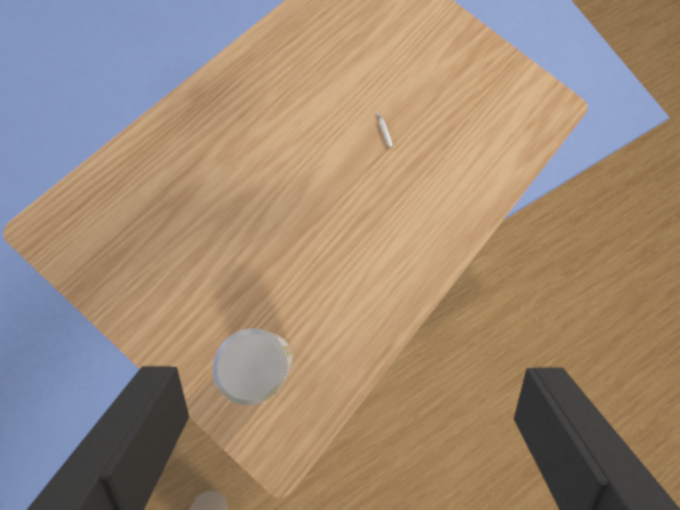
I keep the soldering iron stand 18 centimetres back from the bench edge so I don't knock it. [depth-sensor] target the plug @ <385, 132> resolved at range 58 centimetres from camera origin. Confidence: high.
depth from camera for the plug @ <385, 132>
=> 58 centimetres.
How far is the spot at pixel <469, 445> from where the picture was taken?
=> 131.4 centimetres.
